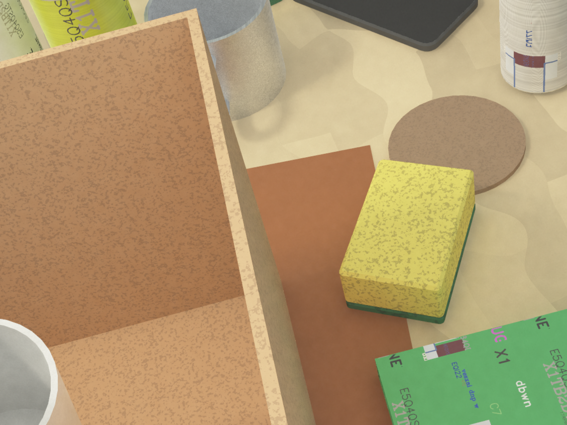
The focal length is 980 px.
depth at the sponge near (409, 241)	584 millimetres.
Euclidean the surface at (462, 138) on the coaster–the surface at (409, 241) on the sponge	123 millimetres.
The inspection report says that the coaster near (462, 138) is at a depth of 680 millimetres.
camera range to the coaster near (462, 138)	680 millimetres.
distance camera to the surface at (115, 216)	553 millimetres.
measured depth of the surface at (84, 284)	591 millimetres.
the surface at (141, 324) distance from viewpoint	627 millimetres.
